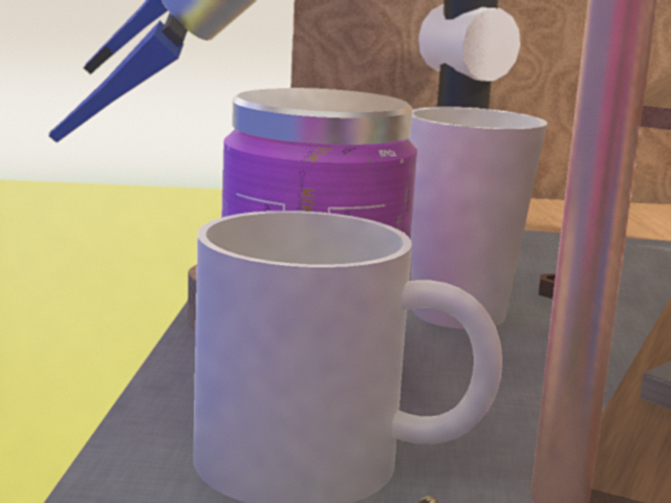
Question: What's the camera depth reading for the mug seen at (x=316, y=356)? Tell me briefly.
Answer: Roughly 13.8 inches from the viewpoint.

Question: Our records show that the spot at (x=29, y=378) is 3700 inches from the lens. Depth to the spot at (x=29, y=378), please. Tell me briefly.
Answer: I think there's been a mix-up: it looks like 105 inches, not 3700 inches.

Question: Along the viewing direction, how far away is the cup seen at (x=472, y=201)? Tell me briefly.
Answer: Estimated at 20.9 inches.

